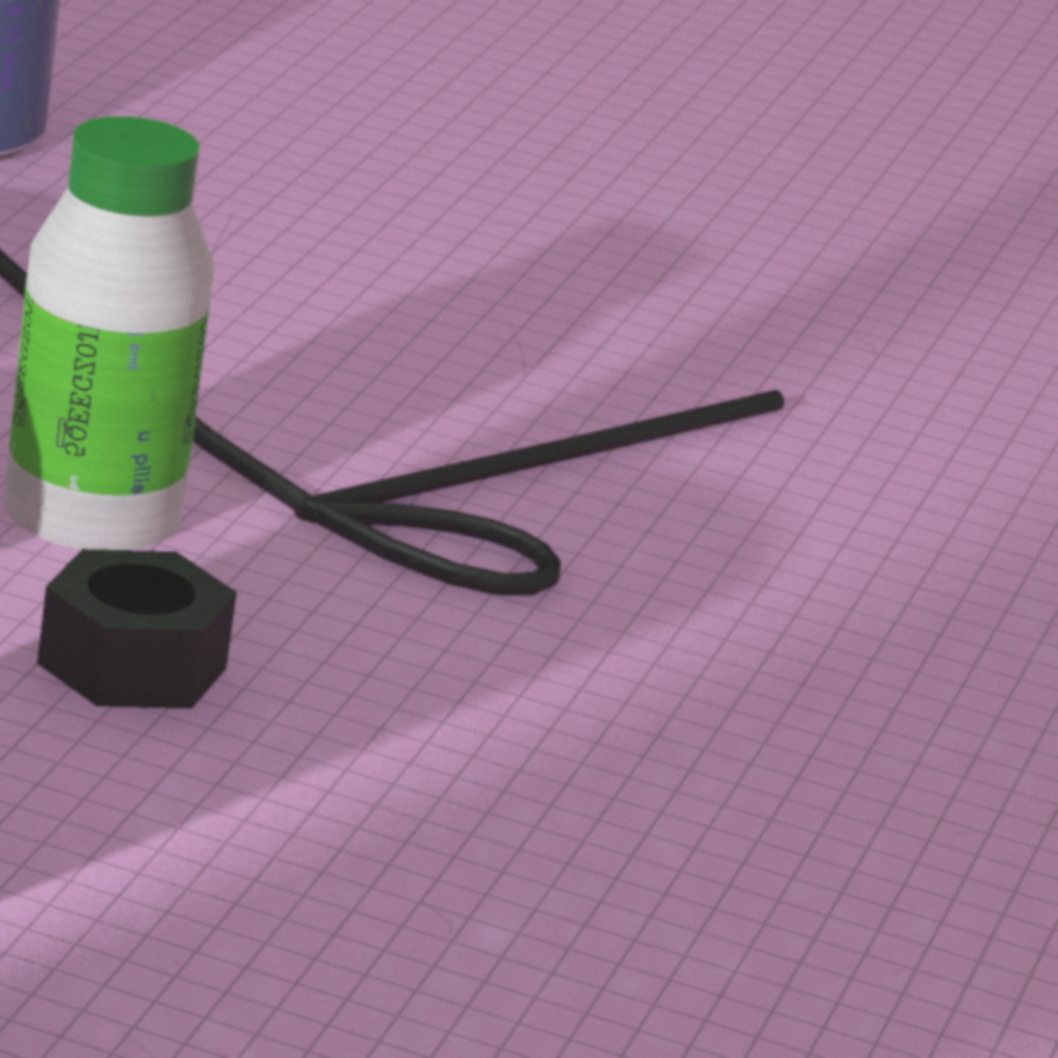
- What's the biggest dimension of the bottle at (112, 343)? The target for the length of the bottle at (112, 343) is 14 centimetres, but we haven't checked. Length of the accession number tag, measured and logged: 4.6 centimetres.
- approximately 10.4 centimetres
